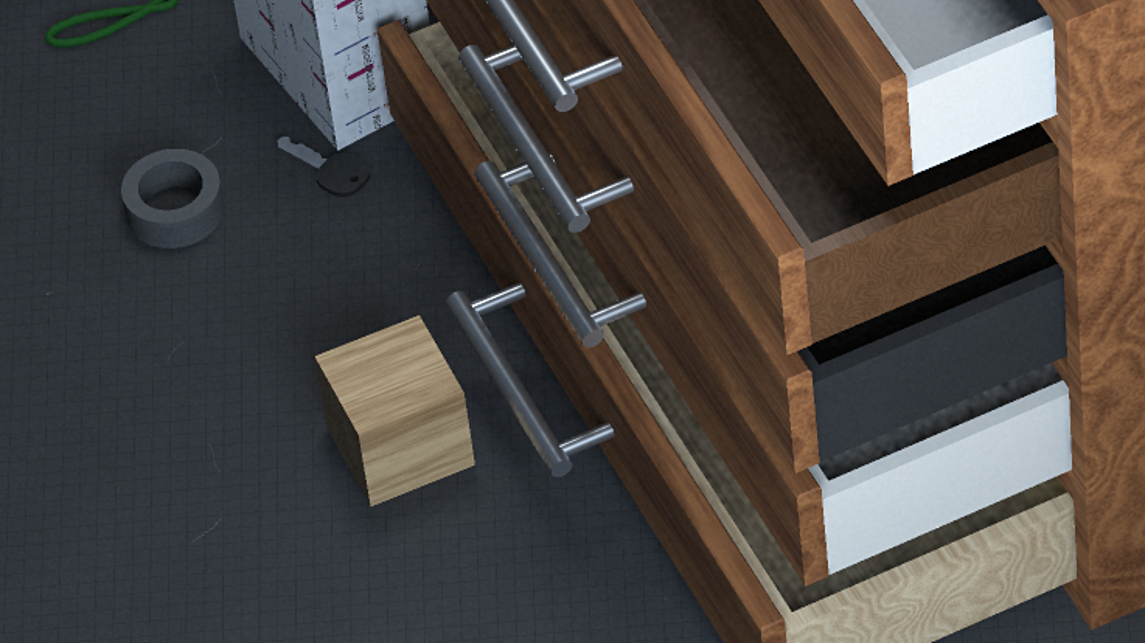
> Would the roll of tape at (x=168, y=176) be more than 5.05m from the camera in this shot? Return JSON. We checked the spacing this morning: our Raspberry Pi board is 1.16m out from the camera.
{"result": false}
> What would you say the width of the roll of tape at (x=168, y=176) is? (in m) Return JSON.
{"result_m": 0.05}
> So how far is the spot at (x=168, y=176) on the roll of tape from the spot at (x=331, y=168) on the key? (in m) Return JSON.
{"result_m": 0.08}
